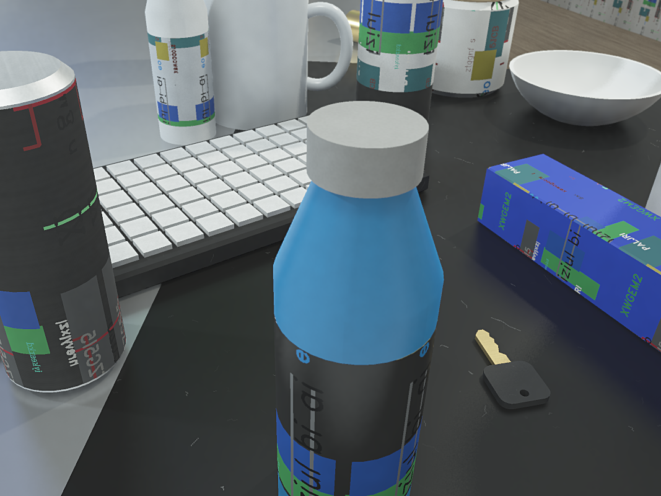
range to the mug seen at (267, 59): 0.483 meters
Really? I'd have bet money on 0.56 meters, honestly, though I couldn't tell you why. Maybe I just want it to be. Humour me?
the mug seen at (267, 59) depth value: 0.483 meters
